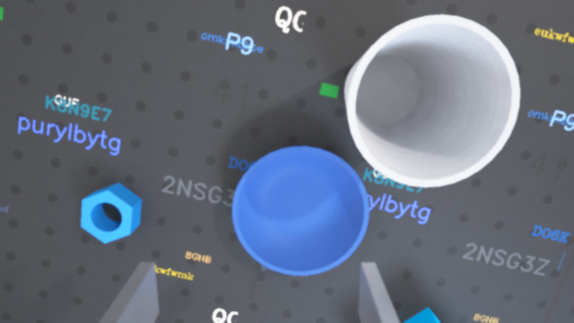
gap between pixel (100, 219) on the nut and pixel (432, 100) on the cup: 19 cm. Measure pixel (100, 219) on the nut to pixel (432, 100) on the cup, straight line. 19 cm
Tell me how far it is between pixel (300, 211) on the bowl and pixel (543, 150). 13.8 cm
